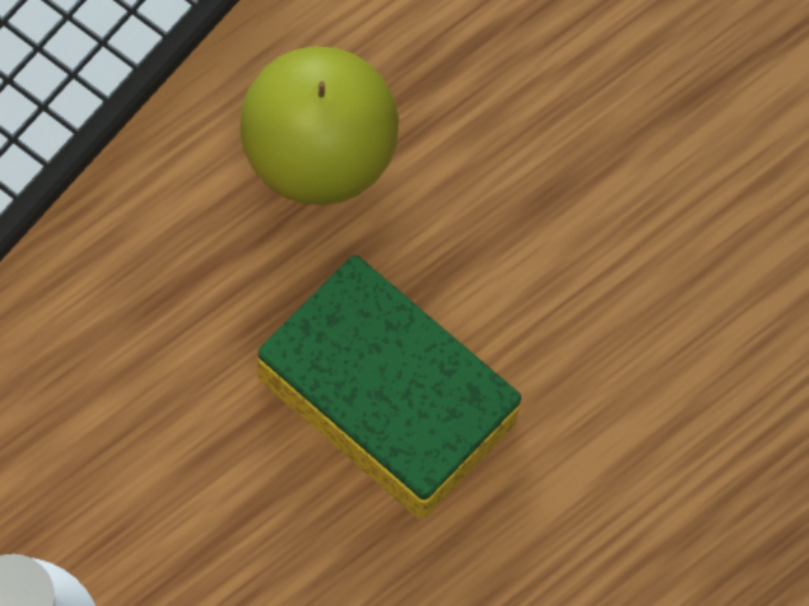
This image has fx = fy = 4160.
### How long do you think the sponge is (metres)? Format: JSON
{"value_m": 0.09}

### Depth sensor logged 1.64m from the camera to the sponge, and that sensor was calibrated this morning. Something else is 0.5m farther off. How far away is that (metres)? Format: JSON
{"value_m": 2.14}

